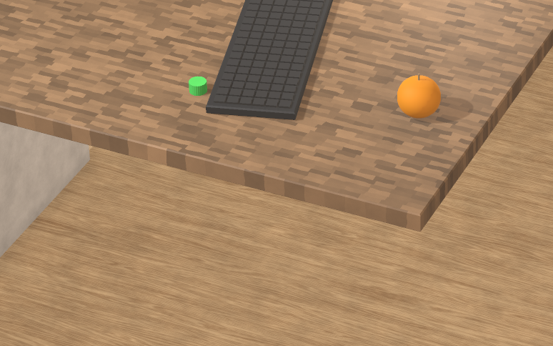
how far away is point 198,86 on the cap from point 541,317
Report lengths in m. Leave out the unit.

1.27

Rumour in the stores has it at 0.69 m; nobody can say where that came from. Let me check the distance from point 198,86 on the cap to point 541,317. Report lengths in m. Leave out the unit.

1.27

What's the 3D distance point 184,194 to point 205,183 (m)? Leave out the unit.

0.05

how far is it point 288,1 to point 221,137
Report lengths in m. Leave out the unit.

0.35

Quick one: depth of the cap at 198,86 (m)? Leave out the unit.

3.61

